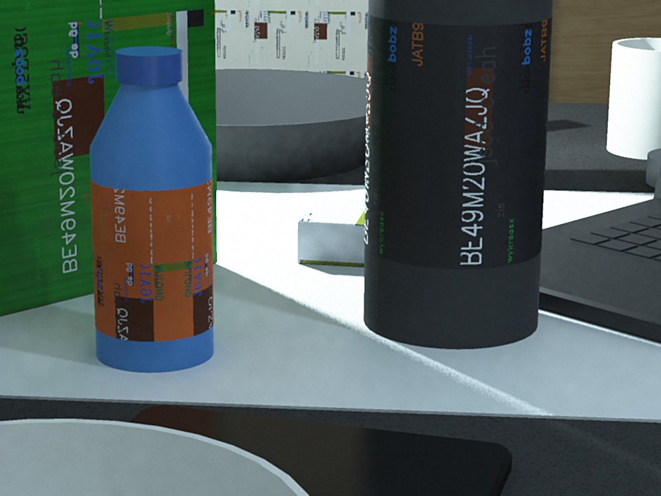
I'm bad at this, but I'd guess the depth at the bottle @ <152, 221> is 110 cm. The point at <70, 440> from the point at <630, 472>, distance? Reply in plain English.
About 23.9 cm, straight-line.
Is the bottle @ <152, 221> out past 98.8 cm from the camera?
nope
